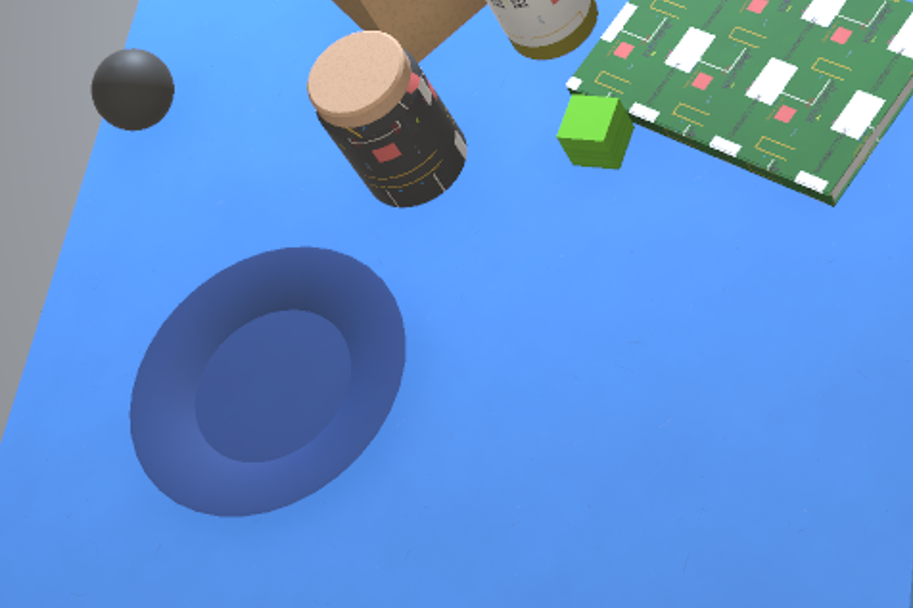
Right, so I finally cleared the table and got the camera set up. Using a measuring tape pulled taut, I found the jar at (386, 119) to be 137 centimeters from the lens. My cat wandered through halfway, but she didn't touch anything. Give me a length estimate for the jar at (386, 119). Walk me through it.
Distance from the camera ≈ 137.0 cm, as given
Endpoints: (335, 42), (437, 195)
Span in the image = sqrt((437 - 335)^2 + (195 - 42)^2) = 184 px
Focal length ≈ 2220 px
True span = distance from the camera * span in the image / focal length = 137.0 * 184 / 2220 = 11.4 cm
